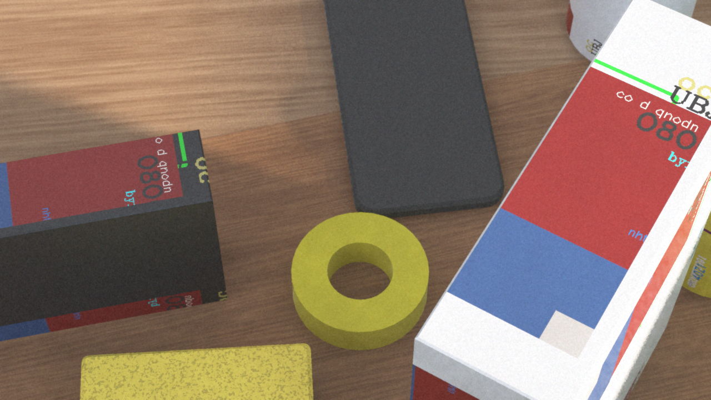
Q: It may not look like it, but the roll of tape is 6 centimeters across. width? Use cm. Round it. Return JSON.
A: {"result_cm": 6}
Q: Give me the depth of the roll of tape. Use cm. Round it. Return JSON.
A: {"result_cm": 65}
